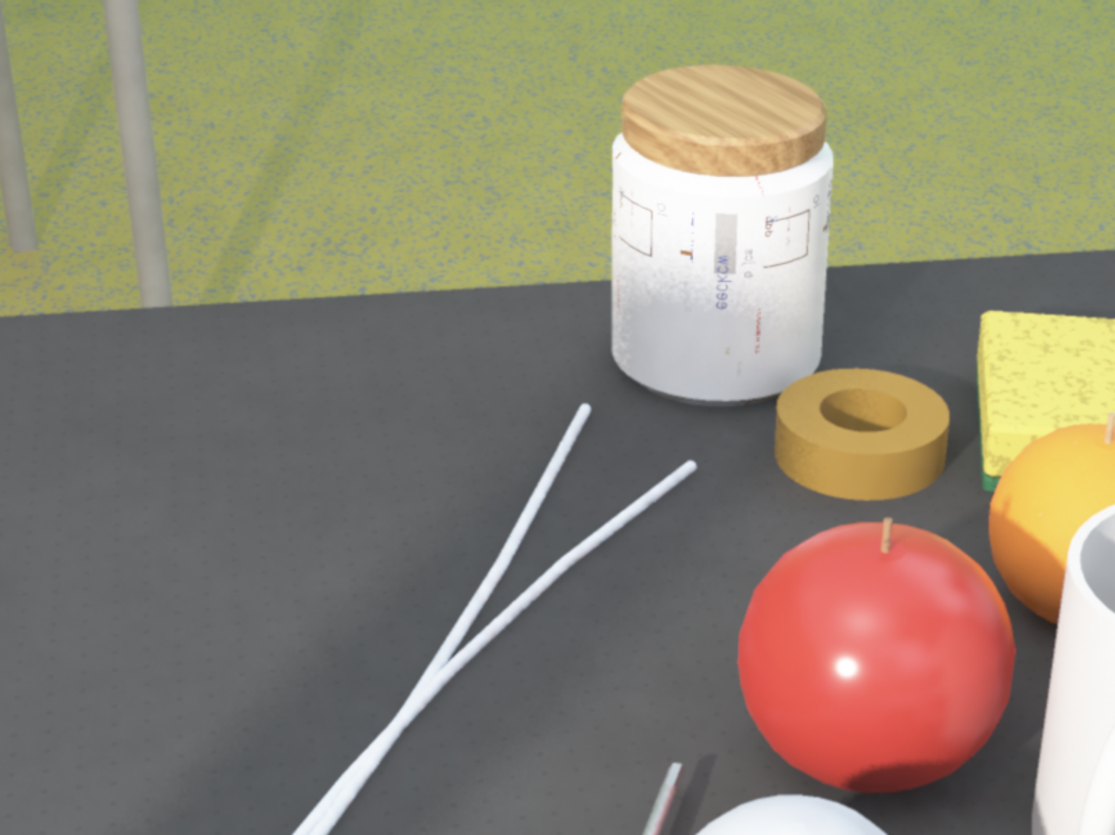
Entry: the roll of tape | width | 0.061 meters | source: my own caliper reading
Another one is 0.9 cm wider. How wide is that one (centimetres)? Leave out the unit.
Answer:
7
